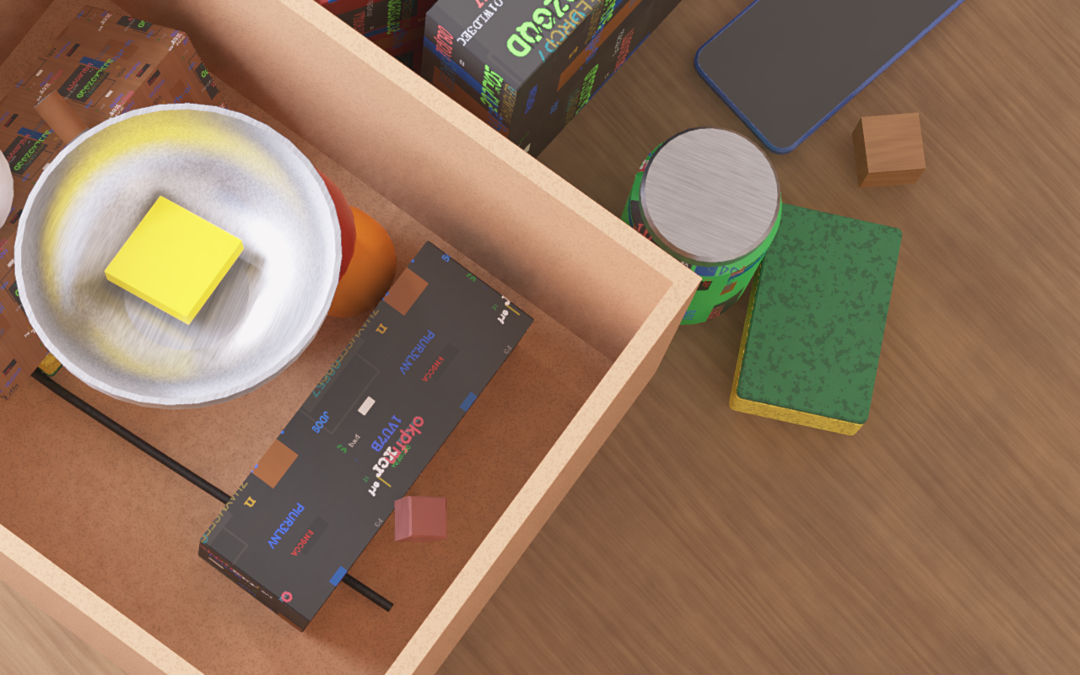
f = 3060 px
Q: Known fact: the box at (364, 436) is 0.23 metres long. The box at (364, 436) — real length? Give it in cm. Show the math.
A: Actual size: about 23.0 cm (as stated)
No estimate is needed, so the answer is 23.0 cm.
